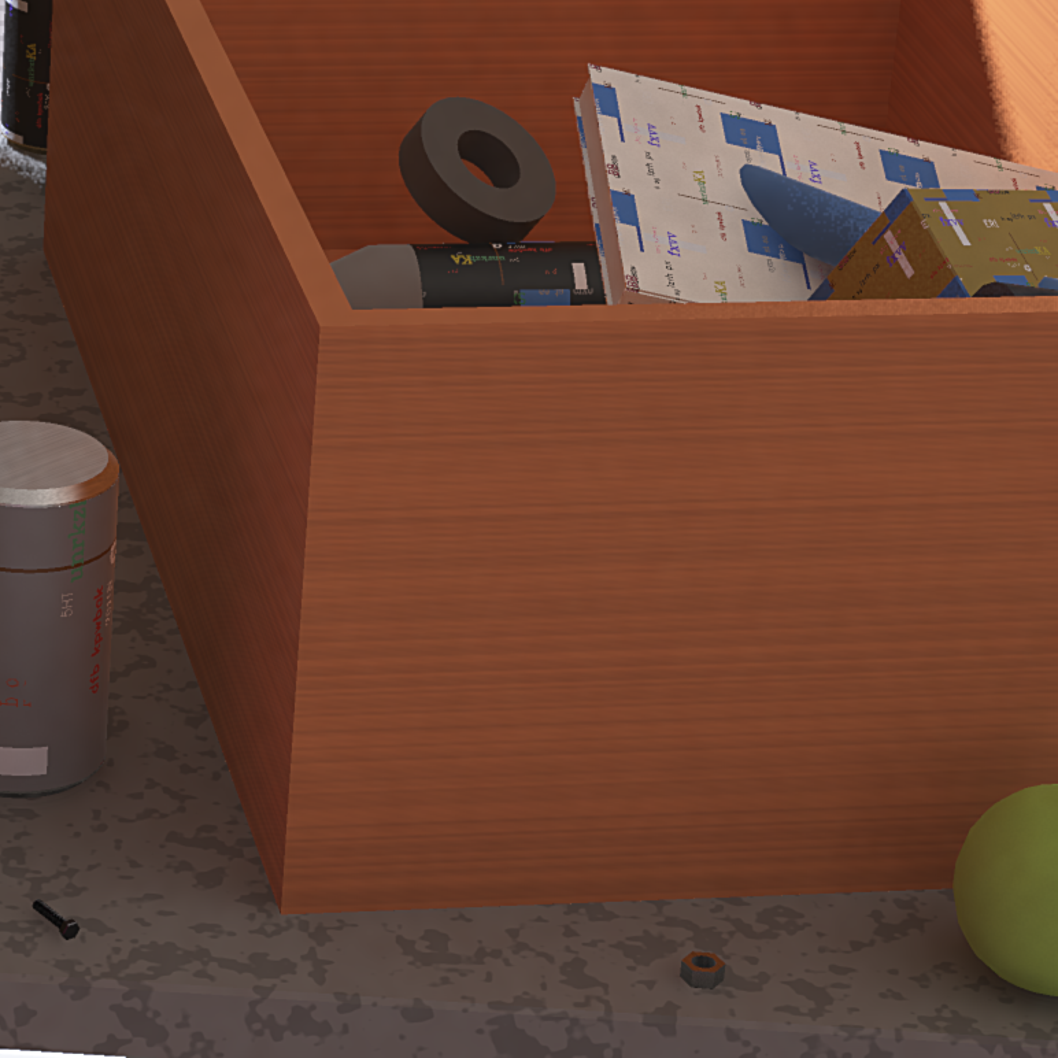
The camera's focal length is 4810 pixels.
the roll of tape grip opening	7 centimetres
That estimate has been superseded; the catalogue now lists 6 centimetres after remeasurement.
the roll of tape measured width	6 centimetres
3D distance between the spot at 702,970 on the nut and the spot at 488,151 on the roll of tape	51 centimetres
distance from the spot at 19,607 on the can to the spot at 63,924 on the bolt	11 centimetres
